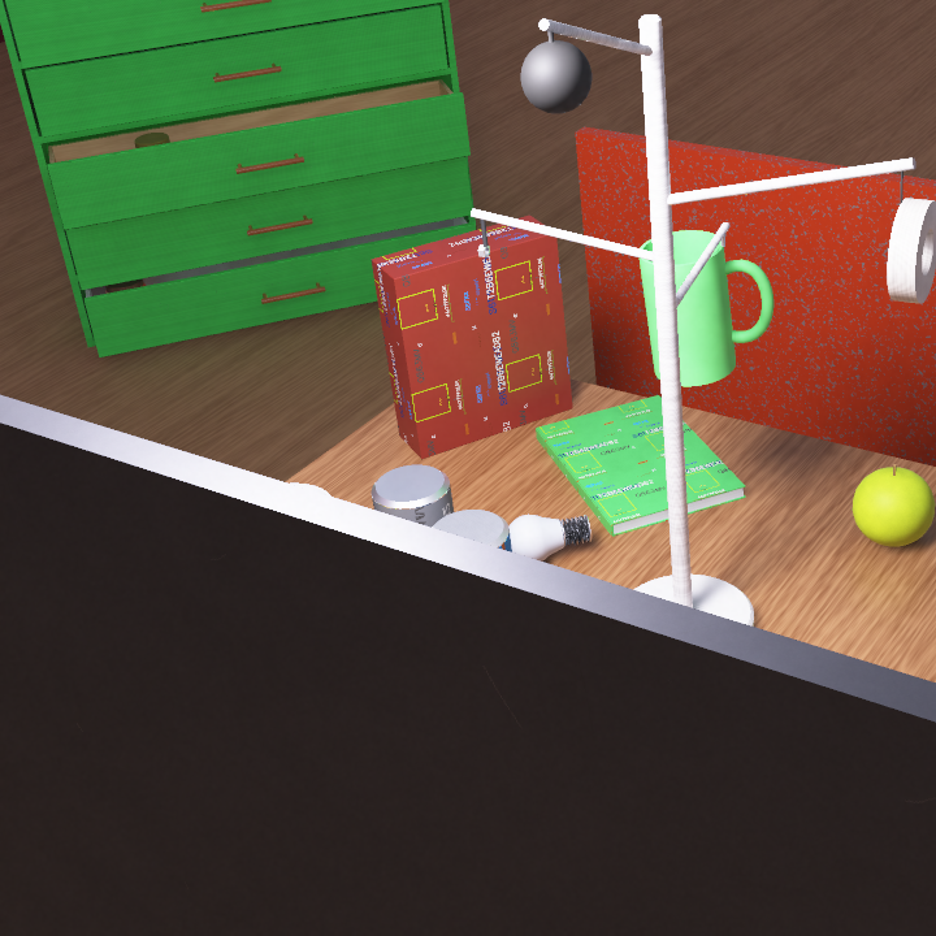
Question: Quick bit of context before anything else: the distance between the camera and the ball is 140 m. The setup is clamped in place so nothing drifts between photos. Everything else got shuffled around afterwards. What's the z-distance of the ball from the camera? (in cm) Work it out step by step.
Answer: 140 m can't be right, so I'll go by the picture.
Actual span ≈ 4.2 cm
Edge pixels: (530, 51), (582, 103)
Span in pixels = √((582 − 530)² + (103 − 51)²) = 74 px
Focal length ≈ 1610 px
Depth = focal length × actual span ÷ span in pixels = 1610 × 4.2 ÷ 74 = 91.4 cm
